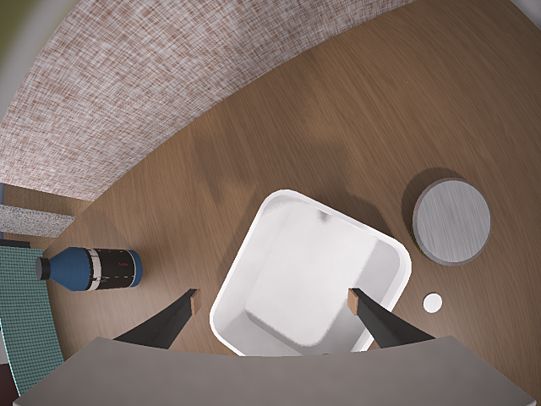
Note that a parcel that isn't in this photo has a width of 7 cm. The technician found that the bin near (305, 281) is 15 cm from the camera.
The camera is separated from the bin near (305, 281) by 15 cm.
